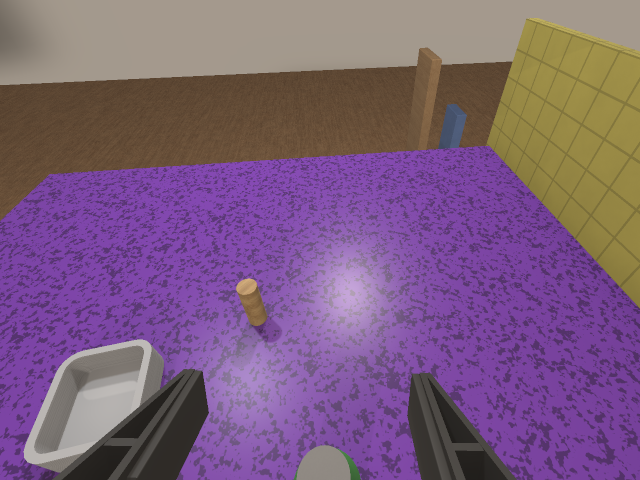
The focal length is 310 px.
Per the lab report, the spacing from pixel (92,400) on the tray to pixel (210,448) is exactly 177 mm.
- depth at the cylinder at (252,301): 457 mm.
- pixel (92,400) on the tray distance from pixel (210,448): 177 mm.
